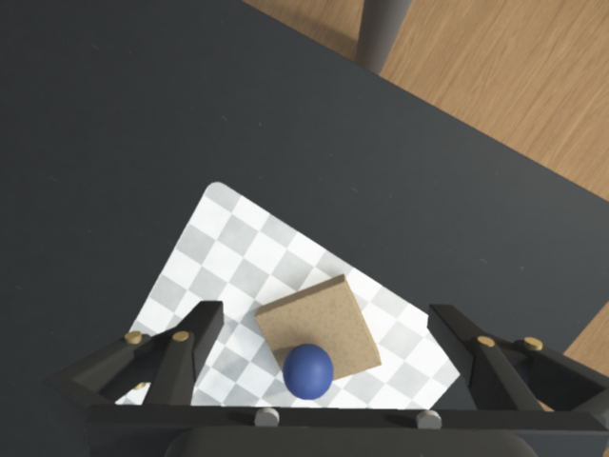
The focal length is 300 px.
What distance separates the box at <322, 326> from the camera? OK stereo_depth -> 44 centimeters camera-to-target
44 centimeters
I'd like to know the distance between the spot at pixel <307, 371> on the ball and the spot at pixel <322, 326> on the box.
~7.3 centimeters
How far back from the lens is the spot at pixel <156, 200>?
~47.1 centimeters
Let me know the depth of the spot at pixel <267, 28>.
~40.7 centimeters
